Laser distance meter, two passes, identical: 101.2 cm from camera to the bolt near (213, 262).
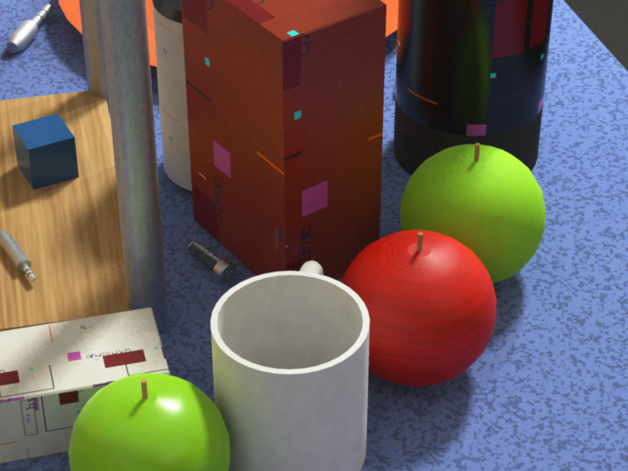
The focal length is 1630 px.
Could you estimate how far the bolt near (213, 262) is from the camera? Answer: 101.2 cm
